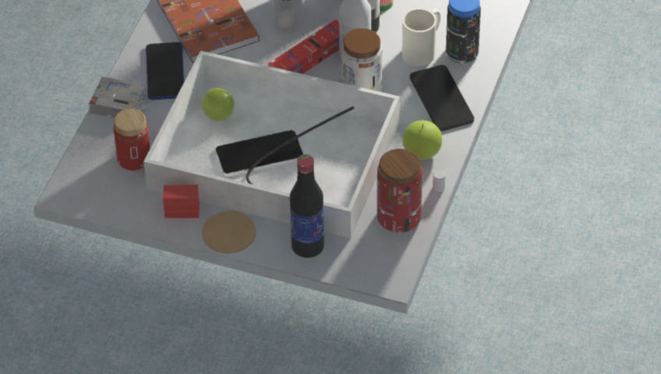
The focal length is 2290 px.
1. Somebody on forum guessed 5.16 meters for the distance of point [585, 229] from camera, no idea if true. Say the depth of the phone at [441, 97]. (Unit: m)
4.4 meters from the camera.
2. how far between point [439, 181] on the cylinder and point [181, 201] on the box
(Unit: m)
Approximately 0.48 meters.
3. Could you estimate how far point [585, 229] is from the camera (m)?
Close to 5.31 meters.
